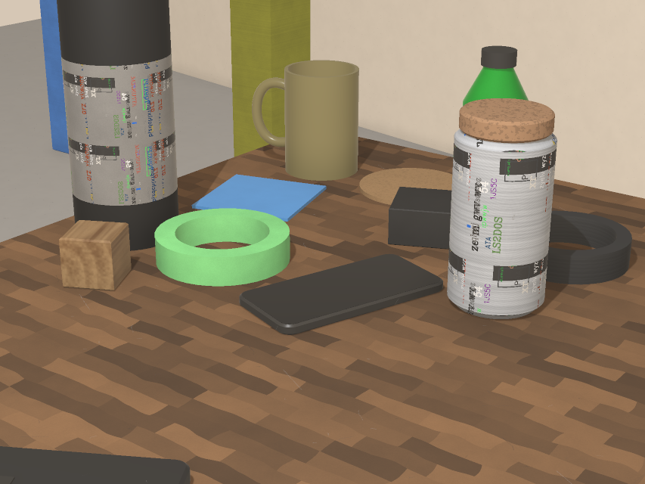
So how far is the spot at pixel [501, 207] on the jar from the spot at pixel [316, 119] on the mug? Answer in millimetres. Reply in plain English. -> roughly 341 mm
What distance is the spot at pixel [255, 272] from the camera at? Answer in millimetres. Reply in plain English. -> Somewhere near 899 mm.
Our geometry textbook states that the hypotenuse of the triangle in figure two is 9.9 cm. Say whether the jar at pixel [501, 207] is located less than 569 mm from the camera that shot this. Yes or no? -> No
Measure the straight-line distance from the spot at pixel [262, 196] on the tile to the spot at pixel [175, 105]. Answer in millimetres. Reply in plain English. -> Somewhere around 3721 mm.
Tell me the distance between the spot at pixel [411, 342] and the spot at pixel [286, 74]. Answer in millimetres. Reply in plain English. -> roughly 394 mm
